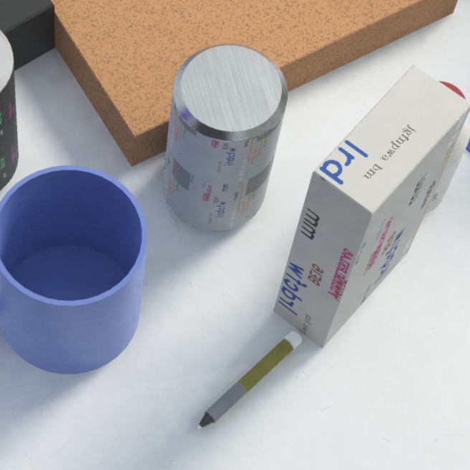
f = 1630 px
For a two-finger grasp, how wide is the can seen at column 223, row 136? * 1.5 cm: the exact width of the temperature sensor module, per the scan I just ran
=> 6.4 cm
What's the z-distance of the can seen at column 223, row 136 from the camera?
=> 92.5 cm
